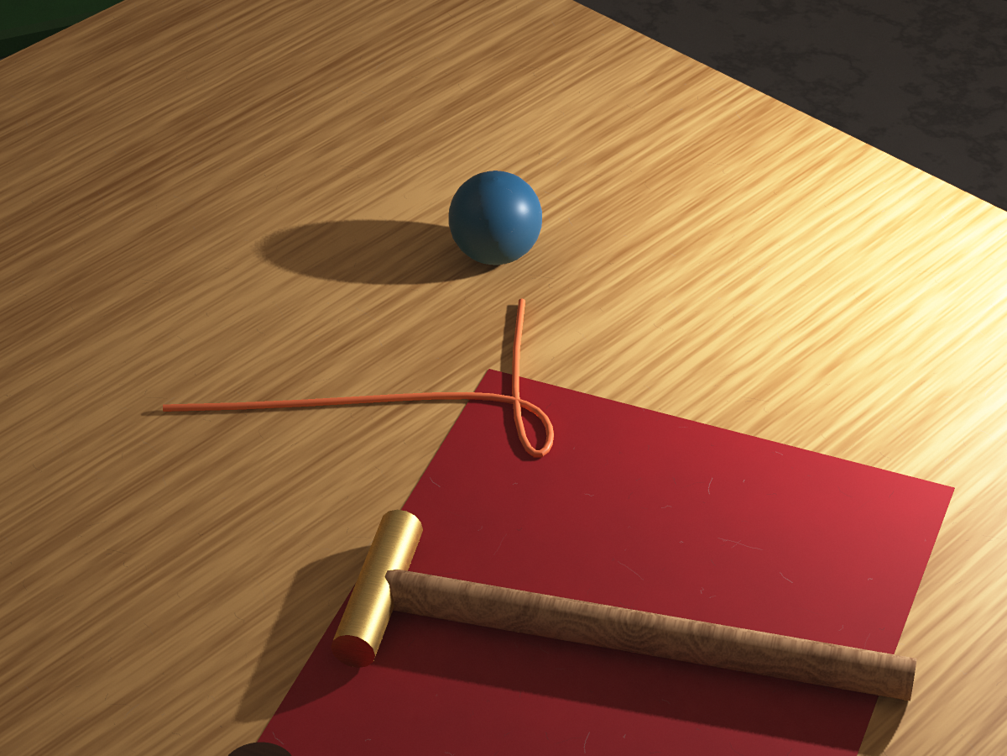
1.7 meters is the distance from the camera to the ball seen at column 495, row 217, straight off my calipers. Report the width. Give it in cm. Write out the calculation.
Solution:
Depth ≈ 170.0 cm, as given
Endpoints: (449, 217), (541, 217)
Size in the image = 541 - 449 = 92 px
Focal length ≈ 2420 px
Actual size = depth * size in the image / focal length = 170.0 * 92 / 2420 = 6.5 cm
